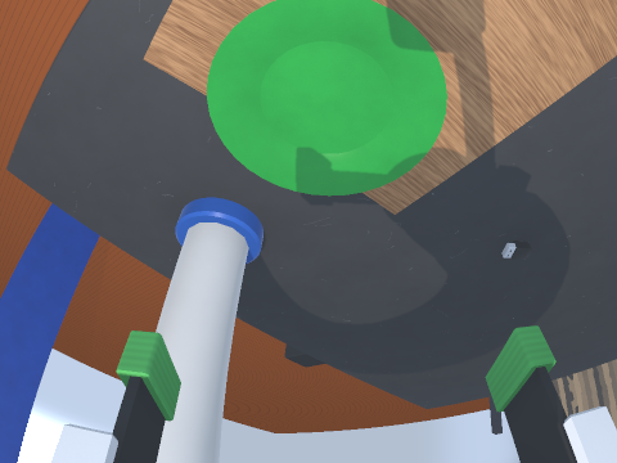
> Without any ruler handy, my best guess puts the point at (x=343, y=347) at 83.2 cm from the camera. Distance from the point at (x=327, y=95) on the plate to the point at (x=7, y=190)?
Approx. 191.3 cm
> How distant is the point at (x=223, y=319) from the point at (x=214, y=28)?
Approx. 21.8 cm
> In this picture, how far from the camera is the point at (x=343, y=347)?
Approx. 60.6 cm
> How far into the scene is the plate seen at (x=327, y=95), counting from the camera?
Approx. 25.4 cm
